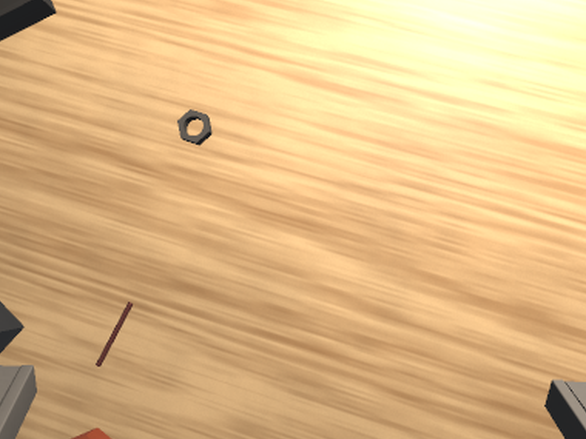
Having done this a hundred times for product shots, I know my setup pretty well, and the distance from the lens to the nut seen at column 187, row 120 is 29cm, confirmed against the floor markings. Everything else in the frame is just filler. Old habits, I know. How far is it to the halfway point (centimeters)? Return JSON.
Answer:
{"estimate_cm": 14.5}
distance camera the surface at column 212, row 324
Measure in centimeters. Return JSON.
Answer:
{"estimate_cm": 28.7}
